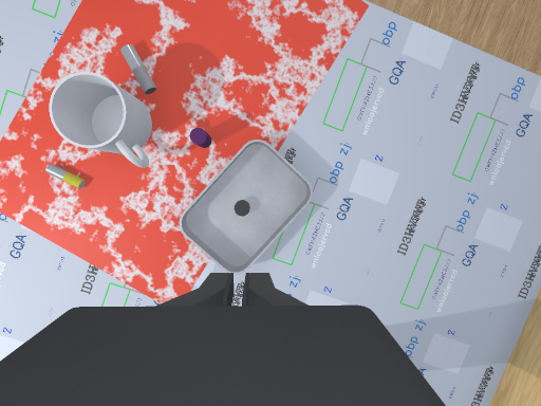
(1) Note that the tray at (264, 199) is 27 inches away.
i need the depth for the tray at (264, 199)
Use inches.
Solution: 27
